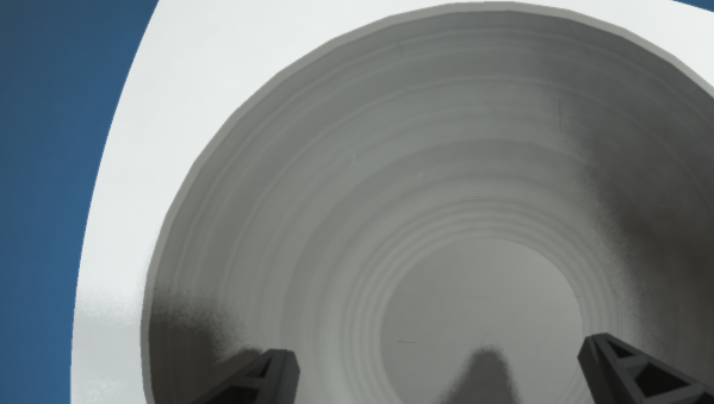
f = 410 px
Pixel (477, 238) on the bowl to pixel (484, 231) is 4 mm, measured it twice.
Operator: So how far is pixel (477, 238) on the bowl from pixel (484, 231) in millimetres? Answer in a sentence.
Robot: It comes to 4 mm.
